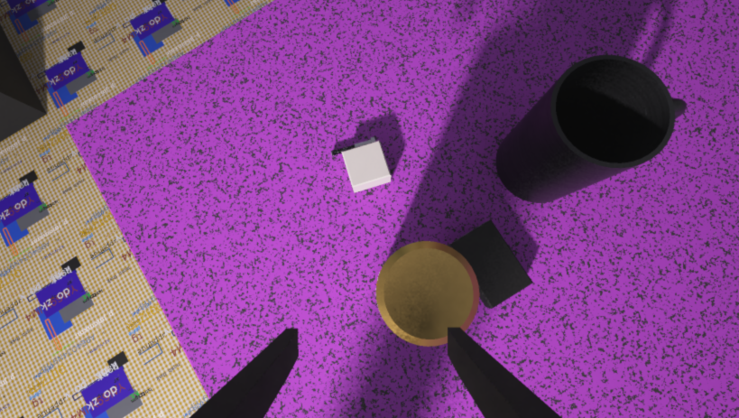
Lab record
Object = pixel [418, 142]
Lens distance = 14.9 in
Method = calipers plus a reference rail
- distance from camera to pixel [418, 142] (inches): 14.9
